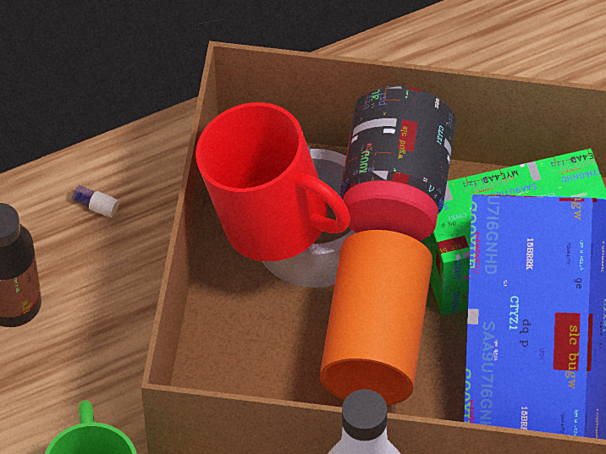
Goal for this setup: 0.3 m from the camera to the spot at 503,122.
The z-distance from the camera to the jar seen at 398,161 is 2.5 m.
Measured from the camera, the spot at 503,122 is 2.63 m away.
